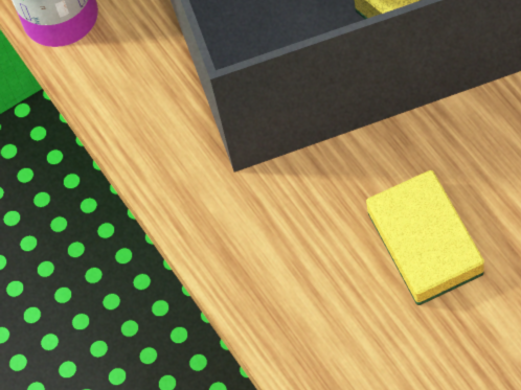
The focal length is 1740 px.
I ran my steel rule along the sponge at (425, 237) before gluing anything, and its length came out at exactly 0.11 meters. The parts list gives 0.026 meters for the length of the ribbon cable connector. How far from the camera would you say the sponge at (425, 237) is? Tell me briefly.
It's 1.6 meters away.

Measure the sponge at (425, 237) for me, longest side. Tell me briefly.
0.11 meters.

